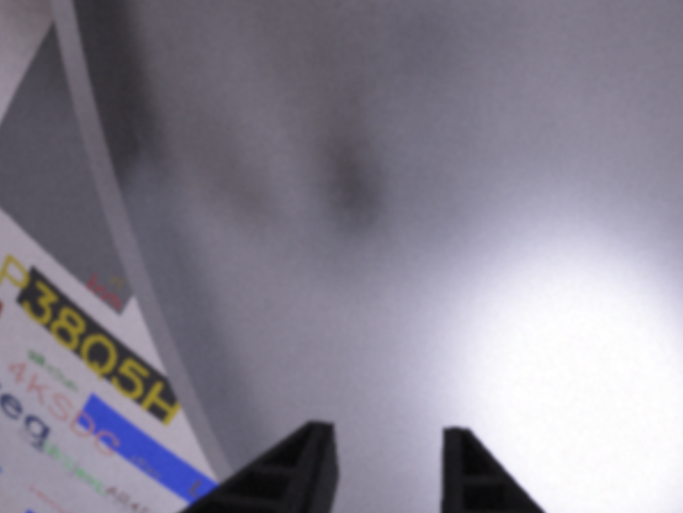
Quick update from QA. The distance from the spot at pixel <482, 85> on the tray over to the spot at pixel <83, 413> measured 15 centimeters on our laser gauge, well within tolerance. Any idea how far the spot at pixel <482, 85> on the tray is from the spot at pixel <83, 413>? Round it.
15 centimeters.
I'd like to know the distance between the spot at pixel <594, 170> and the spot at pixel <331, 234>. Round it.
6 centimeters.
